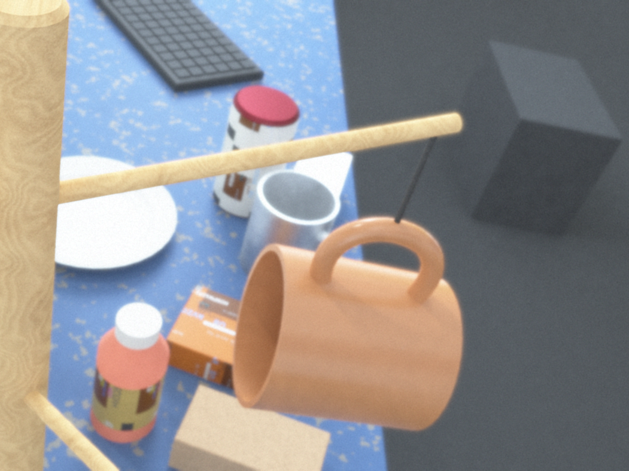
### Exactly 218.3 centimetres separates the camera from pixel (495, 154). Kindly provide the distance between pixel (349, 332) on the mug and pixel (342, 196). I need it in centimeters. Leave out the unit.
55.2

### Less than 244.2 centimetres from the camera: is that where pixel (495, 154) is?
Yep.

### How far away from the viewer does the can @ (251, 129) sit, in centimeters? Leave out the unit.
72.9

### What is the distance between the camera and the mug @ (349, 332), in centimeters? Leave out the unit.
32.6

